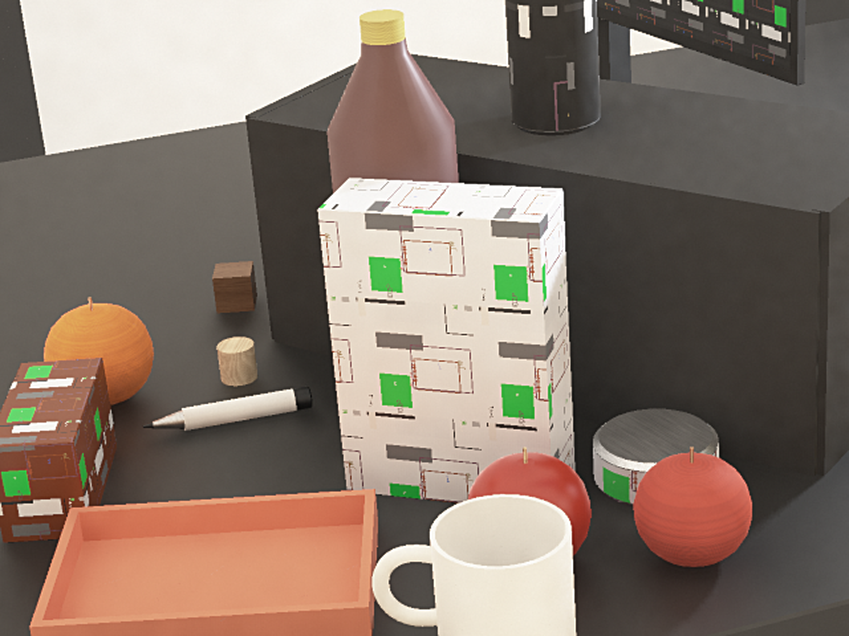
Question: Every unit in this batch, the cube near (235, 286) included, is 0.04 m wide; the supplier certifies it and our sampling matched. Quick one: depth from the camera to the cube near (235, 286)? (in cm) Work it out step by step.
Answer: Real span ≈ 4.0 cm (your figure)
Edges: (214, 288), (255, 285)
Apparent span = √((255 - 214)² + (288 - 285)²) = 41 px
Focal length ≈ 1860 px
Depth = focal length · real span / apparent span = 1860 · 4.0 / 41 = 181.5 cm
